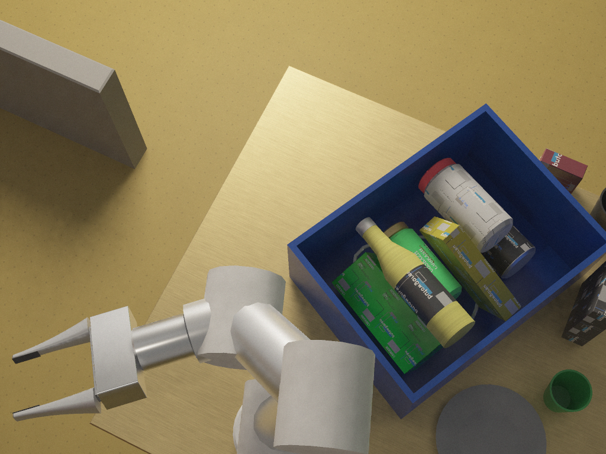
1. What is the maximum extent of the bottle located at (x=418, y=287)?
0.23 m
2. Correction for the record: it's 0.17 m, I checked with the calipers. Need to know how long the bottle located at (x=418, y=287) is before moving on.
0.17 m
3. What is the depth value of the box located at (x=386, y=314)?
0.99 m
